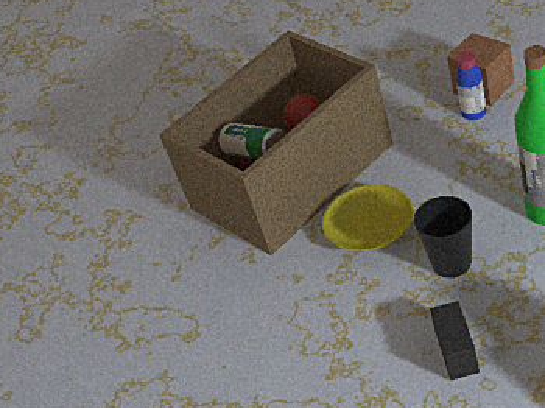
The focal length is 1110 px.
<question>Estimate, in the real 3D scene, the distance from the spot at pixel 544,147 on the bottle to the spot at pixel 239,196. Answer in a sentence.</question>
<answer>I get 0.46 metres.</answer>
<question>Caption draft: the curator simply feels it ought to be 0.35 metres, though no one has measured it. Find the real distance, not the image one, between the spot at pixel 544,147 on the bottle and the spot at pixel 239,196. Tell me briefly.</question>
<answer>0.46 metres or so.</answer>
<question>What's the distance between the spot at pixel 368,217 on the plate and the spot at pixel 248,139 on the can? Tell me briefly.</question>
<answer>About 0.23 metres.</answer>
